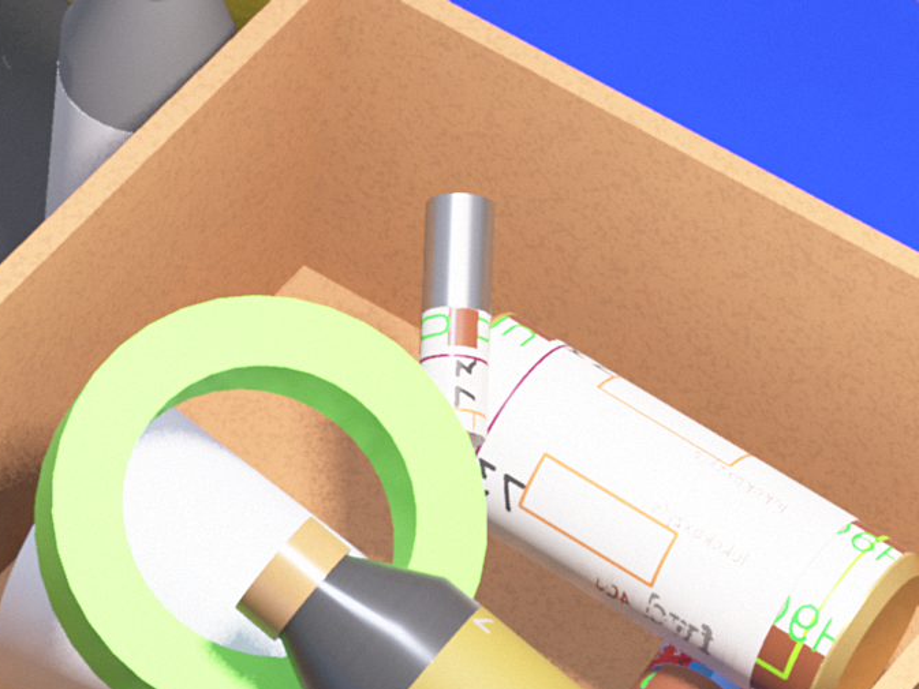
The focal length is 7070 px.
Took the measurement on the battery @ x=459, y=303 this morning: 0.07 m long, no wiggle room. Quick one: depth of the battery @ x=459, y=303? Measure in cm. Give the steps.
Physical size = 7.0 cm (as stated)
Opposite edges: (452, 406), (460, 193)
Size in the image = sqrt((460 - 452)^2 + (406 - 193)^2) = 213 px
Distance from the camera = focal length * physical size / size in the image = 7070 * 7.0 / 213 = 232.3 cm
